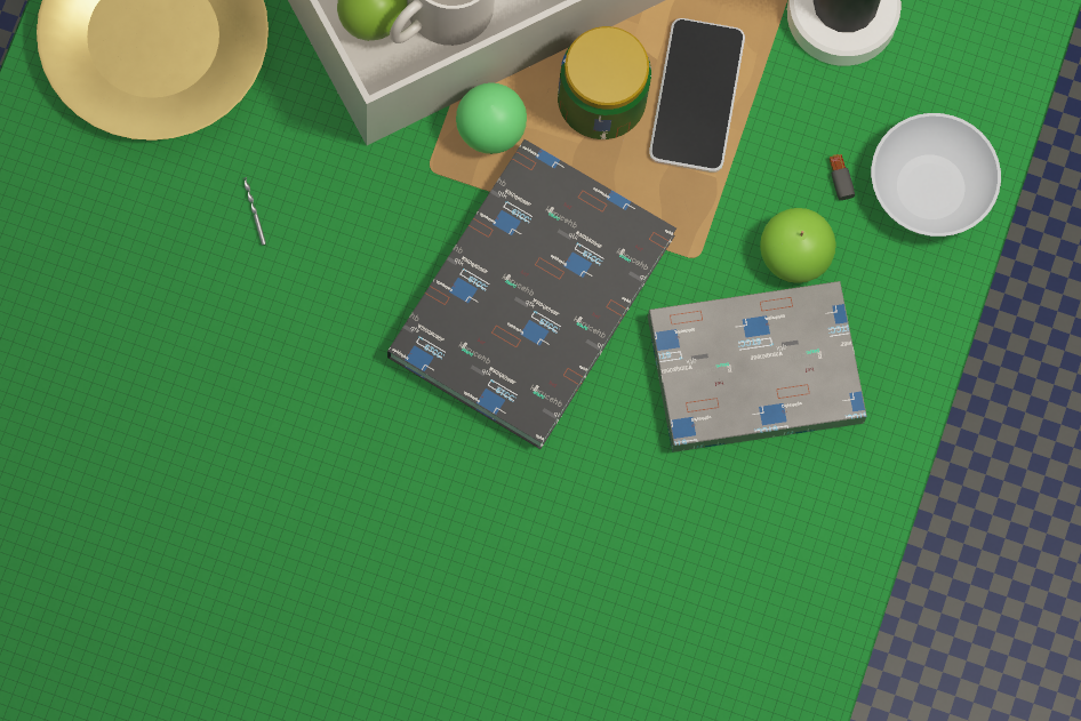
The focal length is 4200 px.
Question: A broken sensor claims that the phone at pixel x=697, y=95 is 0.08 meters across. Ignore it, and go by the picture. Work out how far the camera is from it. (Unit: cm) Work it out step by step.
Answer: Actual size ~ 6.9 cm
Opposite edges: (661, 89), (733, 101)
Size in the image = sqrt((733 - 661)**2 + (101 - 89)**2) = 73 px
Distance from the camera = focal length * actual size / size in the image = 4200 * 6.9 / 73 = 397.0 cm
